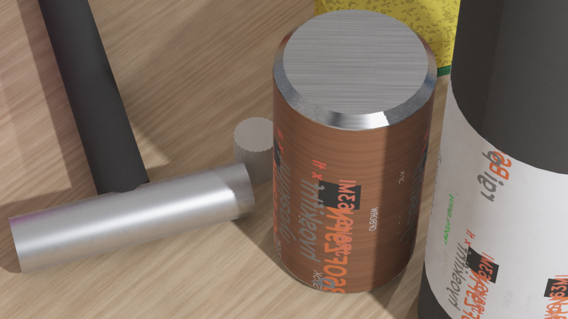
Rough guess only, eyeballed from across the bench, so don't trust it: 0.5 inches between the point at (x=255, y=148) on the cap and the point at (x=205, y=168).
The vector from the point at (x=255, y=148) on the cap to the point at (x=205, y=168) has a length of 1 inch.
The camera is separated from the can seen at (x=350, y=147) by 21.6 inches.
